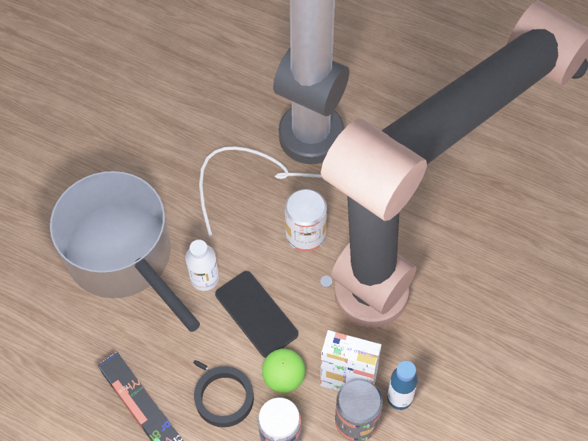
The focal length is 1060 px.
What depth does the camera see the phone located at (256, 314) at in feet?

6ft

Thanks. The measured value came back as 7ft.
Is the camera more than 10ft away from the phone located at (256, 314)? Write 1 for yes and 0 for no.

0

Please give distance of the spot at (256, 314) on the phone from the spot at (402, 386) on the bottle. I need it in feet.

1ft

